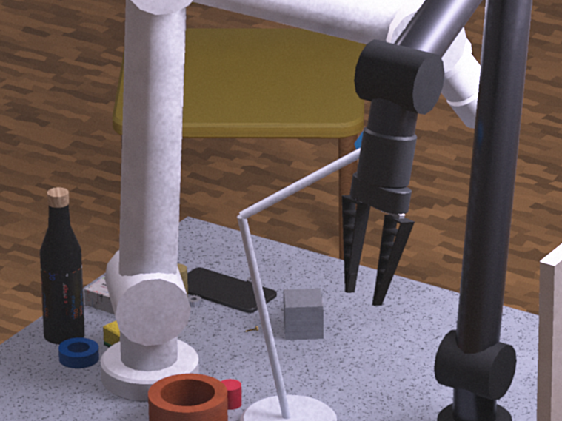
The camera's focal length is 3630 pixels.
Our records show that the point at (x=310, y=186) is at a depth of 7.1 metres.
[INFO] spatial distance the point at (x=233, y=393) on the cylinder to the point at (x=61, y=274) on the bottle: 0.33 metres
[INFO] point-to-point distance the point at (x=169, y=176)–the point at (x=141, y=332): 0.23 metres
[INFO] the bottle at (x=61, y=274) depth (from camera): 5.17 metres
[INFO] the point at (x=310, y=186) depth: 7.1 metres
